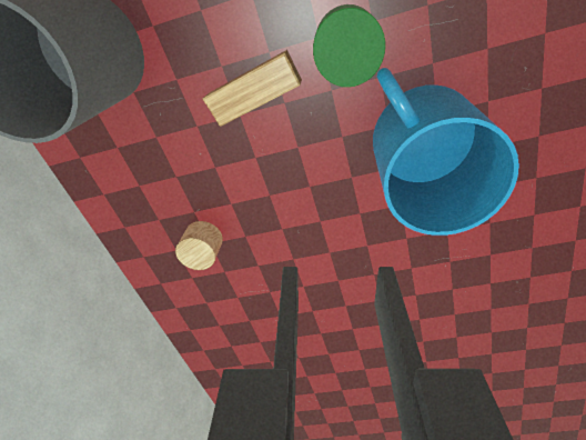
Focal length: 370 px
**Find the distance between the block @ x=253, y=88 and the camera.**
It's roughly 11.8 in from the lens.

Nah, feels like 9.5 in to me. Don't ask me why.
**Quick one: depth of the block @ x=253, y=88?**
11.8 in, roughly.

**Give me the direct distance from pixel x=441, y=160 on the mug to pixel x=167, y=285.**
Estimated: 13.2 in.

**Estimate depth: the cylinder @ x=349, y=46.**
Depth: 10.1 in.

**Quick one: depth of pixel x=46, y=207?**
I'd say 28.1 in.

